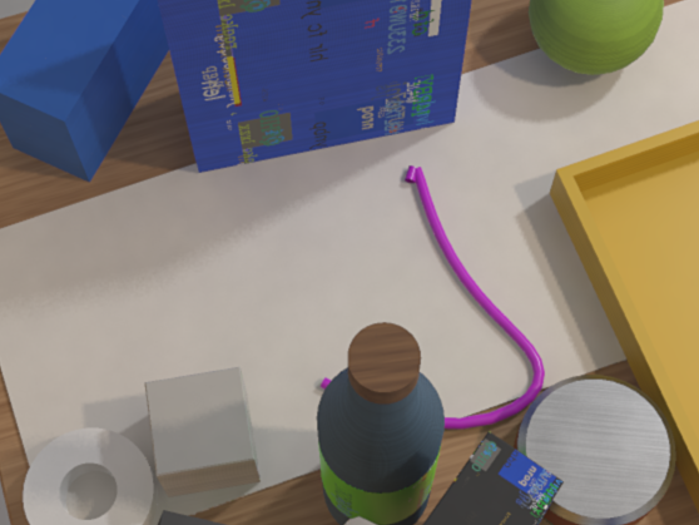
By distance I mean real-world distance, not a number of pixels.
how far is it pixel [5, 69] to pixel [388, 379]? about 350 mm
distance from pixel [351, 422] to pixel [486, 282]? about 232 mm
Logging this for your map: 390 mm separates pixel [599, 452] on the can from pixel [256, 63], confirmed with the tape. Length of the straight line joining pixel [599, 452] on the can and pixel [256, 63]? 390 mm
